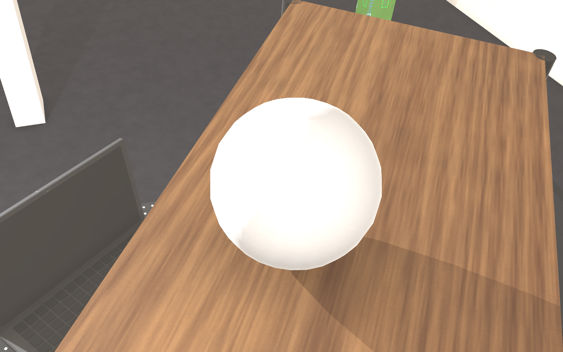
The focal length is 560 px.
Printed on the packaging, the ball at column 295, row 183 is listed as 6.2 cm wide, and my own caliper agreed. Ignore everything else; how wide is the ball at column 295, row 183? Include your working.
Real span = 6.2 cm (your figure)
So the width is 6.2 cm.
